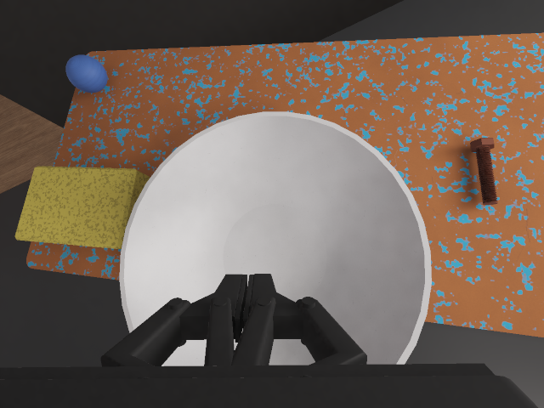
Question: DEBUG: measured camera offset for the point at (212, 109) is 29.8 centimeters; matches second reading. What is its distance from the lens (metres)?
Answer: No need to estimate: it's 0.298 m.

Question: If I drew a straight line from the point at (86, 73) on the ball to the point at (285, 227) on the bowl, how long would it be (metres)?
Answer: I get 0.282 m.

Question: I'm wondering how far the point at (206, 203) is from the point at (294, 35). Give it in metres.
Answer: Straight line: 0.823 m.

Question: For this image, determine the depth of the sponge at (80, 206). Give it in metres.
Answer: The depth is 0.256 m.

